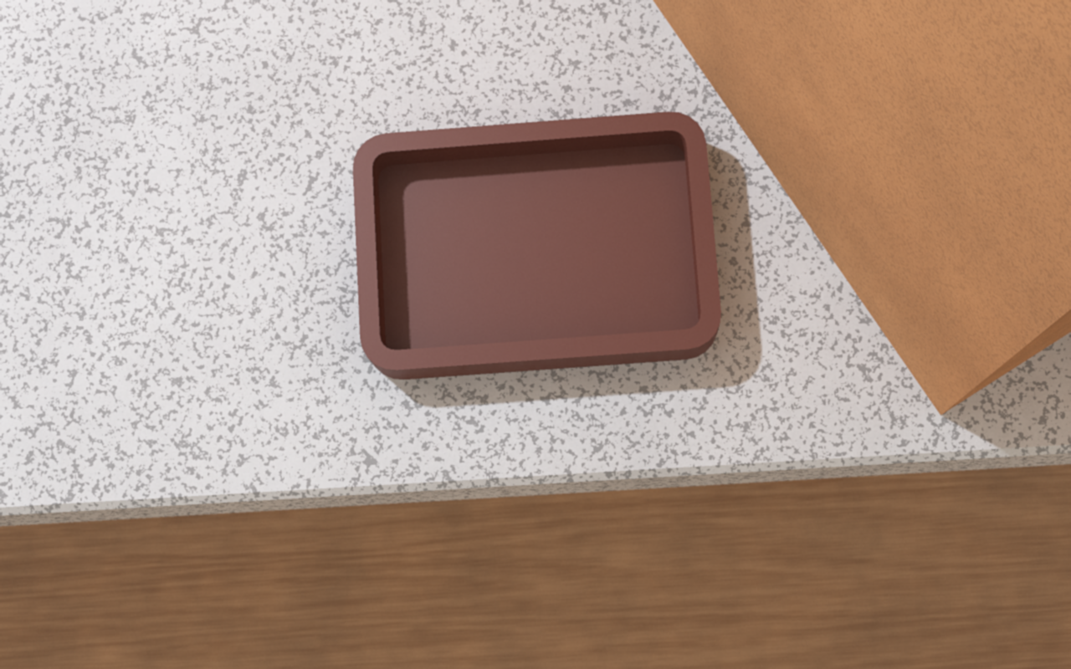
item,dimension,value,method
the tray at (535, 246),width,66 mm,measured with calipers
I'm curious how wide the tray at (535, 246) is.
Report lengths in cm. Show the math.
Actual span = 6.6 cm, as given
Answer: 6.6 cm
